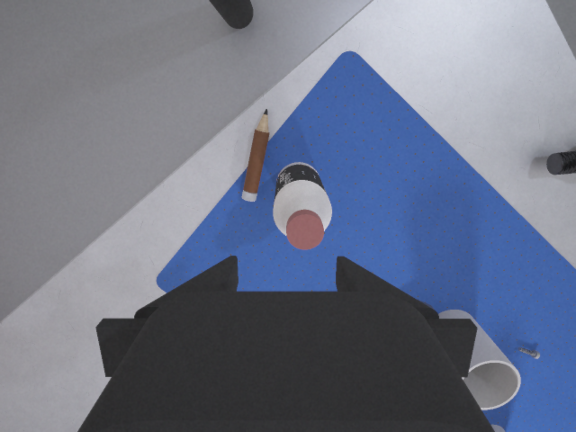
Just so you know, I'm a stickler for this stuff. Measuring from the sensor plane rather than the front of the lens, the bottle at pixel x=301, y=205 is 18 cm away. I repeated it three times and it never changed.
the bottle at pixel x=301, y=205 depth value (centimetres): 18
